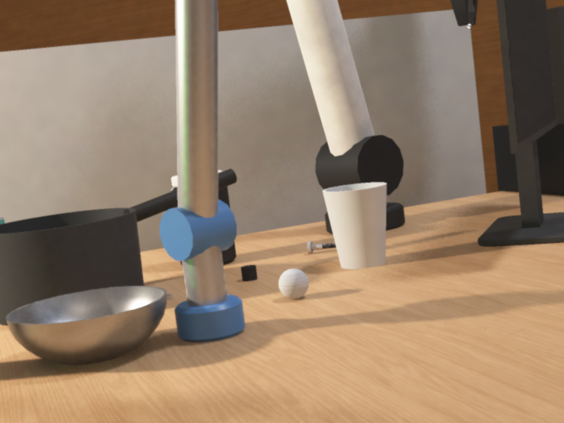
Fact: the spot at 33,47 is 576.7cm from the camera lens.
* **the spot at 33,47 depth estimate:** 576.7cm
